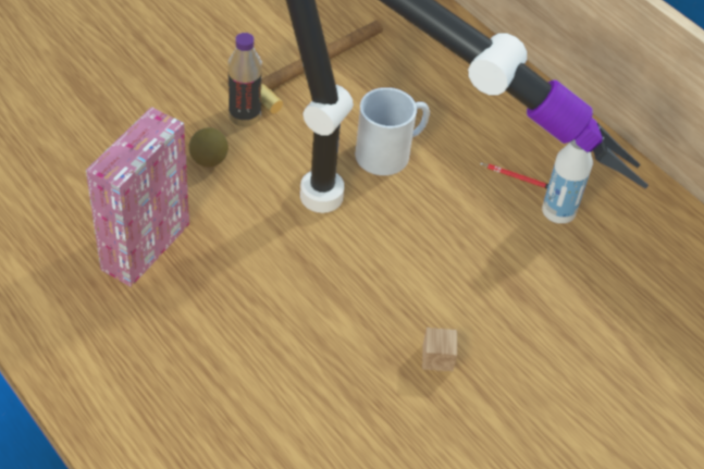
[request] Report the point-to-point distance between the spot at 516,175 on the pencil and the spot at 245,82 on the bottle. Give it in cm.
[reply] About 47 cm.
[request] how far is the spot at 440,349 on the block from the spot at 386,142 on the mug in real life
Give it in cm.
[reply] About 38 cm.
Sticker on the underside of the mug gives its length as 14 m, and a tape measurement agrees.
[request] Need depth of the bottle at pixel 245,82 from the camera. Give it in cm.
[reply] About 199 cm.
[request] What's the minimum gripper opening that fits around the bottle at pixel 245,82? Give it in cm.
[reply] About 5 cm.
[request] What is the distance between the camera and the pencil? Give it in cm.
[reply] About 201 cm.
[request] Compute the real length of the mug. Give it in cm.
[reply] That 14 m doesn't fit this picture. I'd estimate 14 cm.
